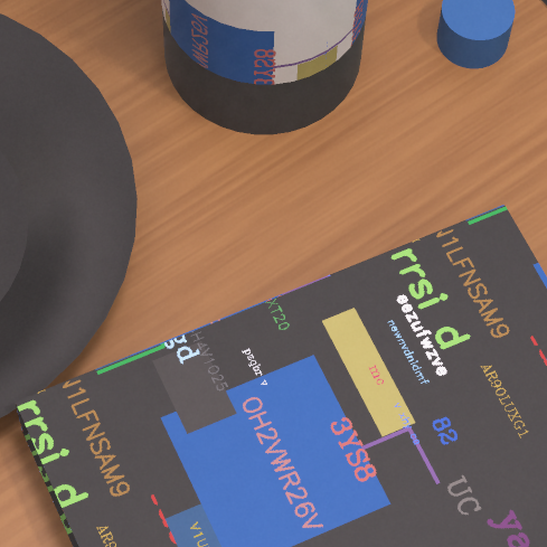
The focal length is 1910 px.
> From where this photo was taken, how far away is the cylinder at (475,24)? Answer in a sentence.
The cylinder at (475,24) sits about 0.841 m away.
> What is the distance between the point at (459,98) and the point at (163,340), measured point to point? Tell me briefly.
Estimated: 0.175 m.
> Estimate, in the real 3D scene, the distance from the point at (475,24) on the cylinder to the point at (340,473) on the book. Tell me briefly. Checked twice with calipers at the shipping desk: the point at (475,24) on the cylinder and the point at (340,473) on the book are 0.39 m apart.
0.39 m
